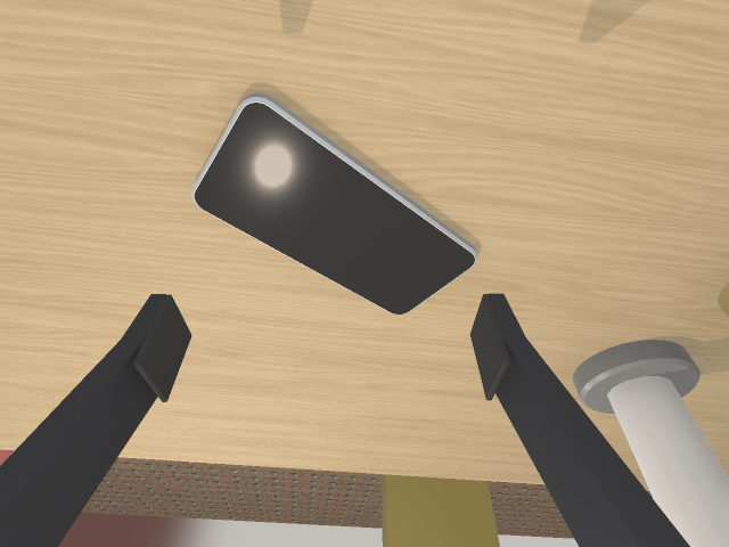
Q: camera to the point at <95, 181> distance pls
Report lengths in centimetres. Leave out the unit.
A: 21.5
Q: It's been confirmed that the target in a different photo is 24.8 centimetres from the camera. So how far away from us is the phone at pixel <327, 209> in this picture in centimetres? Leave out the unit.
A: 21.5
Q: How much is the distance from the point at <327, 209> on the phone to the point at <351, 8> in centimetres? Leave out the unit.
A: 9.3
